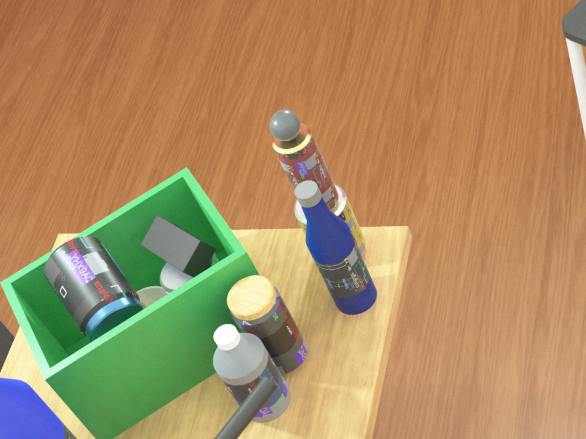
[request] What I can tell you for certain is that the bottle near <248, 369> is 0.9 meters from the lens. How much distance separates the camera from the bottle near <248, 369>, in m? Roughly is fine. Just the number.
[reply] 0.9
